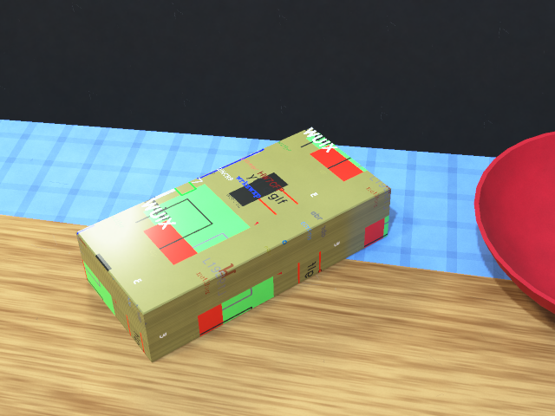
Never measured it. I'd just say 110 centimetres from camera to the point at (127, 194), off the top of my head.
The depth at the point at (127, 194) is 63.8 centimetres.
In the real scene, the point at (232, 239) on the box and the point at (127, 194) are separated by 13.4 centimetres, point to point.
